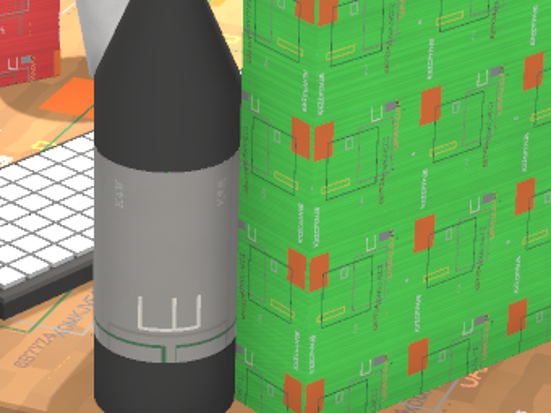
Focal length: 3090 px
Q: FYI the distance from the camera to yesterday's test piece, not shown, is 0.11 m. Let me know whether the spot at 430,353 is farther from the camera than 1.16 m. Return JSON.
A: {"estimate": true}
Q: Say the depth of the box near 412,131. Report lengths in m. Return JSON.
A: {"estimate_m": 1.59}
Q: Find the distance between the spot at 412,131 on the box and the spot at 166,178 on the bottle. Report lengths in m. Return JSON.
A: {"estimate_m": 0.13}
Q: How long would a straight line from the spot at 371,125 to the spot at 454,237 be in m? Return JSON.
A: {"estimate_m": 0.1}
